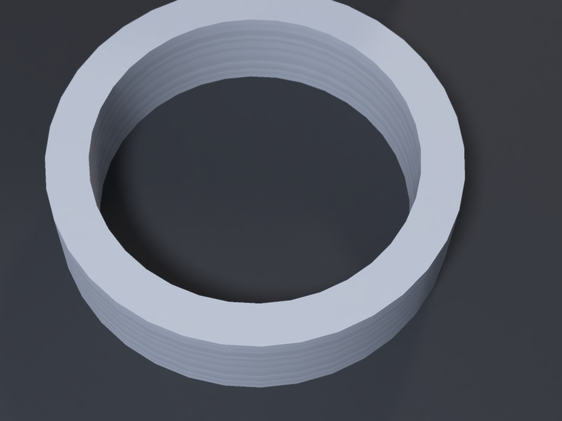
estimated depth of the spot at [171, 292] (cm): 26.6
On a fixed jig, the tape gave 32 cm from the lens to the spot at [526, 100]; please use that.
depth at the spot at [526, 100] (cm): 32
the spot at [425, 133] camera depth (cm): 28.6
